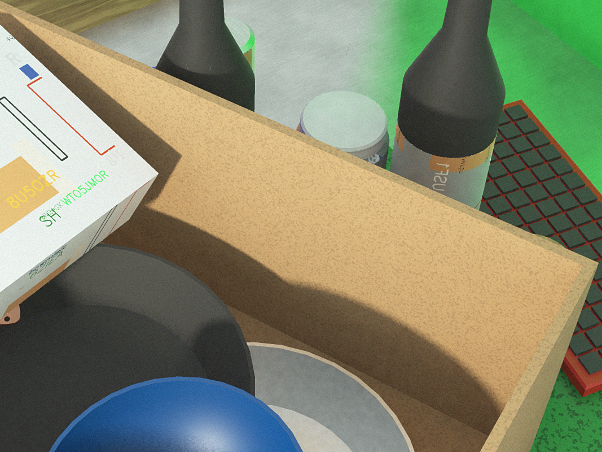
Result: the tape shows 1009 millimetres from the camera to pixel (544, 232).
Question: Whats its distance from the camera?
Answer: 1009 millimetres

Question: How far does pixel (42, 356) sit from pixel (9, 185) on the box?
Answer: 147 millimetres

